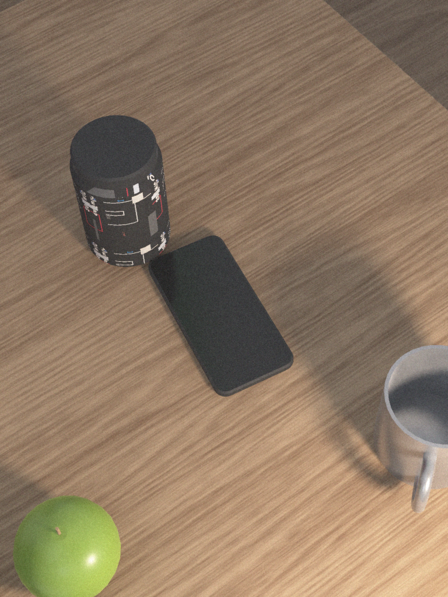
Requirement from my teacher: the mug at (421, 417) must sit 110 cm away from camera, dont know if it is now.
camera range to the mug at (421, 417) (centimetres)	84.3
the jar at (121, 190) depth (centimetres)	84
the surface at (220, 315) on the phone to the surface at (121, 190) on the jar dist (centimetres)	14.6
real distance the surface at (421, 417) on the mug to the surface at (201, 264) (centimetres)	24.2
